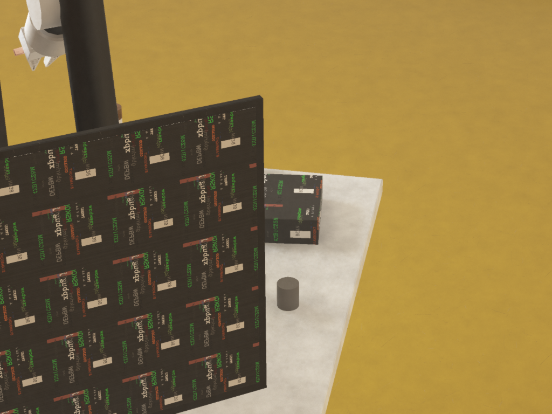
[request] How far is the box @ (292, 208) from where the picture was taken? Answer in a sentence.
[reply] The range from the camera to the box @ (292, 208) is 7 feet.
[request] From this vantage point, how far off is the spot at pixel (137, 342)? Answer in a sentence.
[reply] In camera coordinates, the spot at pixel (137, 342) has a depth of 4.9 feet.
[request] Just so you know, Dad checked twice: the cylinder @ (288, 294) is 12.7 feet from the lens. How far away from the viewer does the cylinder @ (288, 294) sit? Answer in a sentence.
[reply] The cylinder @ (288, 294) sits 12.7 feet from the camera.
